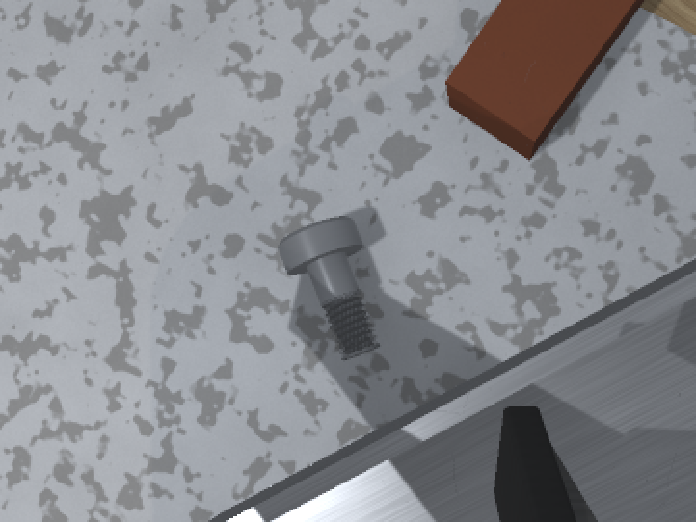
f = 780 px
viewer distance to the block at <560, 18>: 0.204 metres
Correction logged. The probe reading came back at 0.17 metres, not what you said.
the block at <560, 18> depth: 0.17 metres
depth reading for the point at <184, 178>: 0.202 metres
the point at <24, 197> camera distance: 0.209 metres
